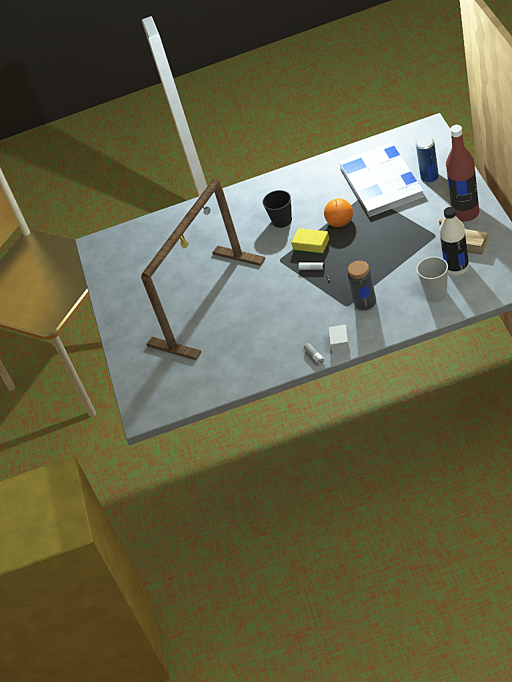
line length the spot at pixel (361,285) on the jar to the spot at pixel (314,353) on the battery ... 0.22 m
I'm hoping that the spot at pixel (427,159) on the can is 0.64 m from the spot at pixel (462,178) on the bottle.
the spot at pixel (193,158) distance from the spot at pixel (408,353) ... 1.12 m
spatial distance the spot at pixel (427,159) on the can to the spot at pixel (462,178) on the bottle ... 0.21 m
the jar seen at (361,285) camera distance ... 3.24 m
